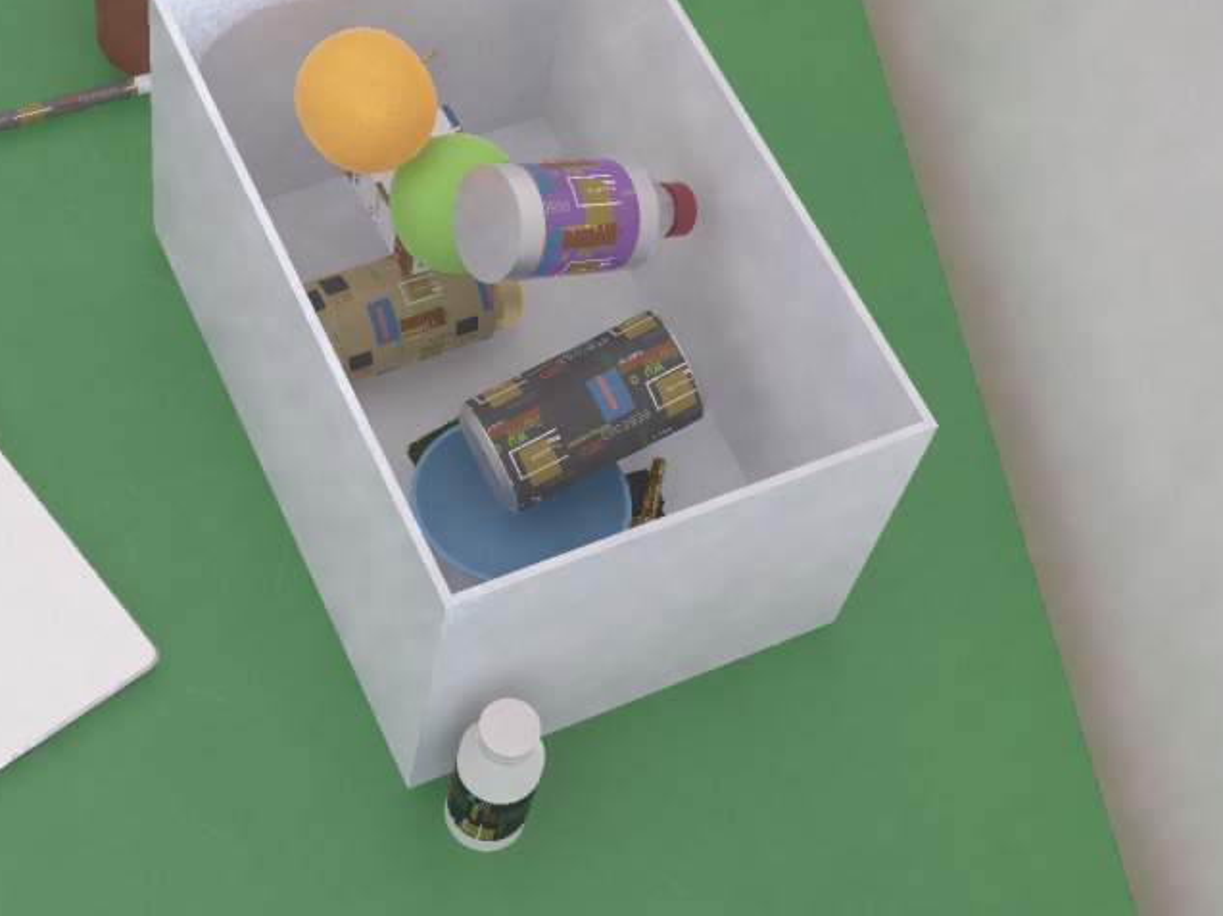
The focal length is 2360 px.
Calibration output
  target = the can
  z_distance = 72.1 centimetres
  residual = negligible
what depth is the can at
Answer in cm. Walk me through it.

Distance from the camera = 72.1 cm (as stated)
There's nothing to calculate: the depth is 72.1 cm.
